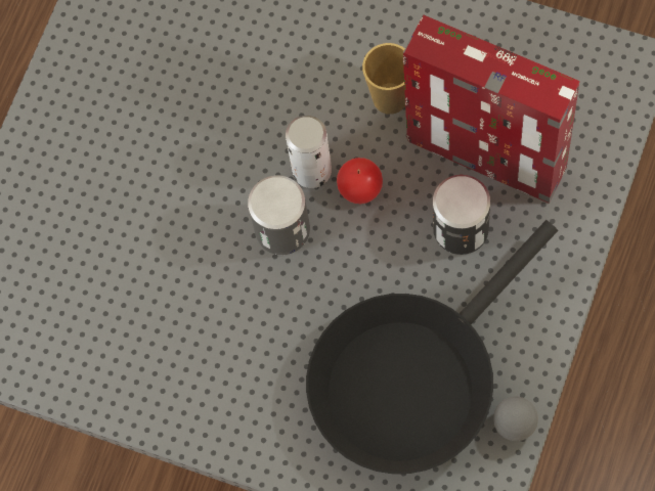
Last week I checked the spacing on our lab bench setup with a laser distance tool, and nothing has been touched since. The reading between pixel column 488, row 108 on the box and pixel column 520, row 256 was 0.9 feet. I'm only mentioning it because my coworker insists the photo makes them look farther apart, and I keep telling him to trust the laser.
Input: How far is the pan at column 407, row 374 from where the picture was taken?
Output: It's 11 feet away.
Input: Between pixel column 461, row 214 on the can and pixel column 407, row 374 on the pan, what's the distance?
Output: 0.9 feet
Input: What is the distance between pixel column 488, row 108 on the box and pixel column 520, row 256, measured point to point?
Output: Straight line: 0.9 feet.
